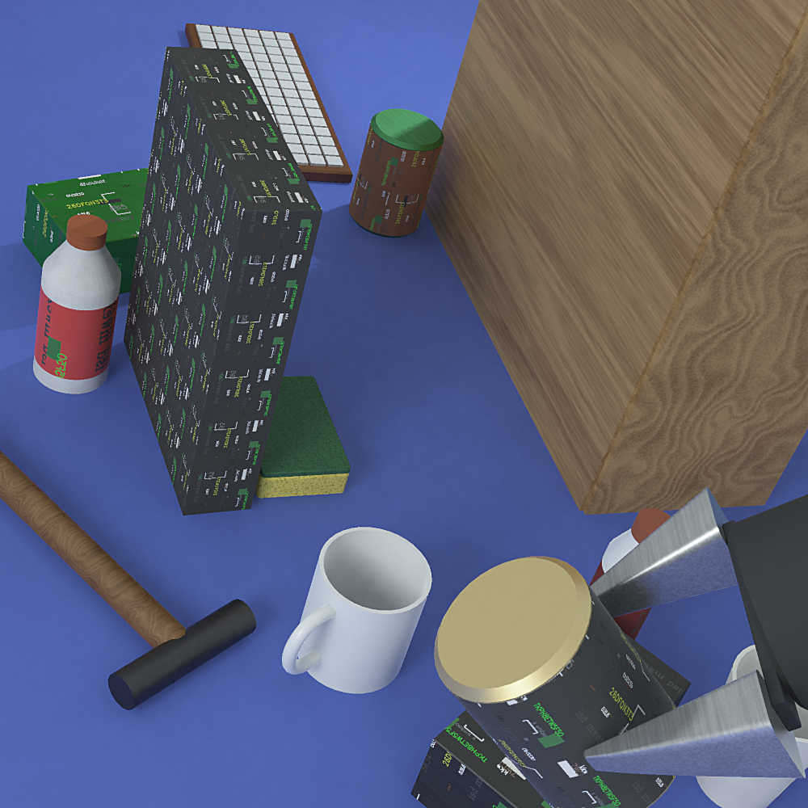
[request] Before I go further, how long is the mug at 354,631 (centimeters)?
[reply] 11.5 cm
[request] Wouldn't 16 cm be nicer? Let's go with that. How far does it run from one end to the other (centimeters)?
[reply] 11.5 cm
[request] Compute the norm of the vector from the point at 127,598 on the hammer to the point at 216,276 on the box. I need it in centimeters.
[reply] 23 cm
